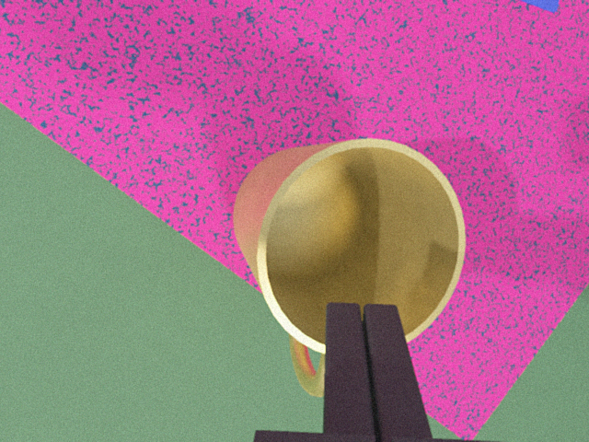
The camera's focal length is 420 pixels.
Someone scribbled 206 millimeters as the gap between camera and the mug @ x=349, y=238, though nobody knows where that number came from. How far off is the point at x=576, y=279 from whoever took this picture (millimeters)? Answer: roughly 320 millimeters
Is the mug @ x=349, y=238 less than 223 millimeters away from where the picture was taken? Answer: no
